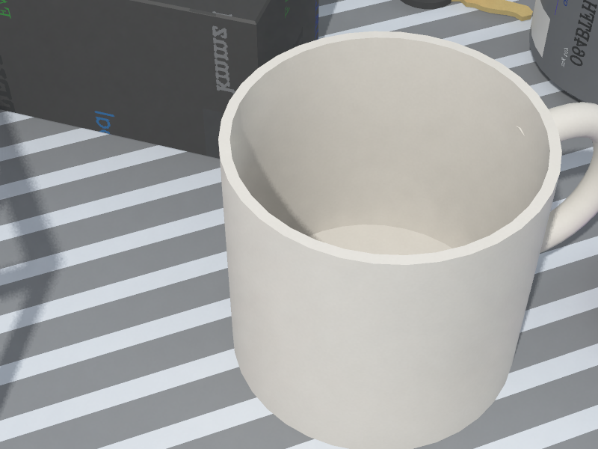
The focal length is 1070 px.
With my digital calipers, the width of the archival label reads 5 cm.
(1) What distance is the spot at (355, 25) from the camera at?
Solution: 44.8 cm
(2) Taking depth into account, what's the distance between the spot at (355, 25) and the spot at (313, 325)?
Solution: 20.7 cm
